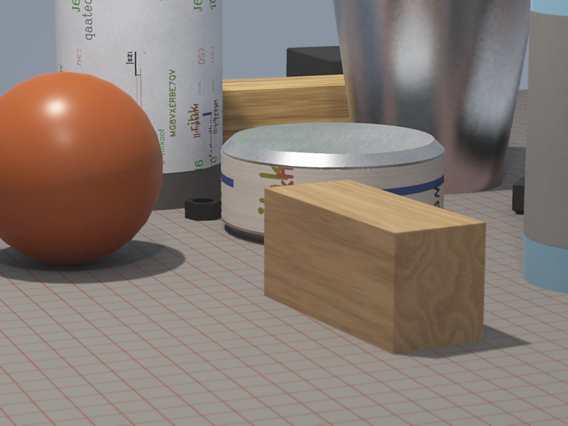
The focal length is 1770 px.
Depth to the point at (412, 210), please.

534 millimeters

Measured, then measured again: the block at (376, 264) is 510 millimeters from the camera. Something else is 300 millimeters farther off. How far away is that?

810 millimeters

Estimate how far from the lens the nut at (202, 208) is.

688 millimeters

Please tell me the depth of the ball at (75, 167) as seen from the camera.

580 millimeters

